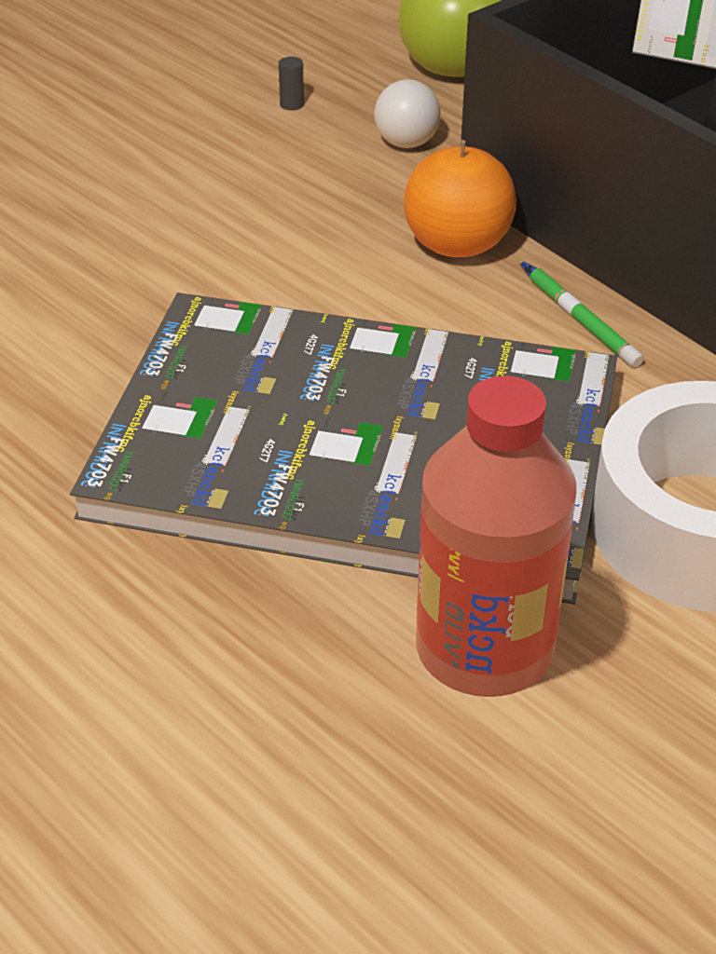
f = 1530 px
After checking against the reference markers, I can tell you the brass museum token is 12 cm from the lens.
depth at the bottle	60.4 cm
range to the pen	85.5 cm
